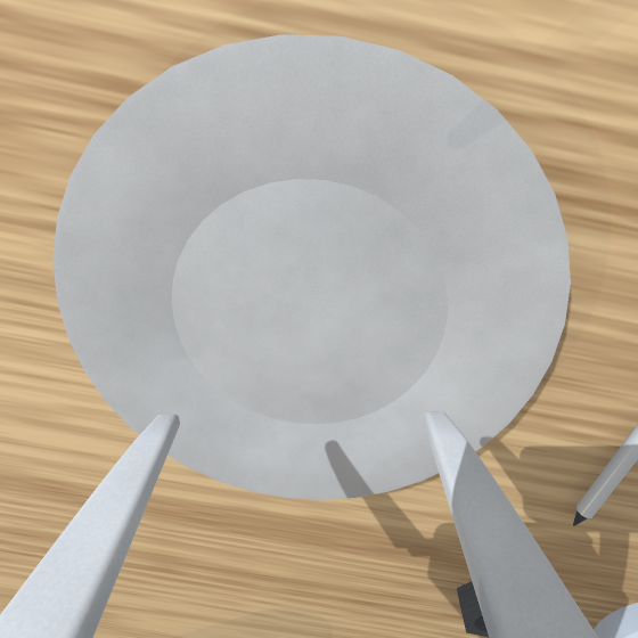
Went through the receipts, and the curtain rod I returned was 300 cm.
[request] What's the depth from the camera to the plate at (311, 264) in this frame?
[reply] About 20.4 cm from the camera.
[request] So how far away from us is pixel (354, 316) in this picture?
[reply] Pixel (354, 316) sits about 21.7 cm away.
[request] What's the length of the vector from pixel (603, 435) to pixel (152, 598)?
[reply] About 36 cm.
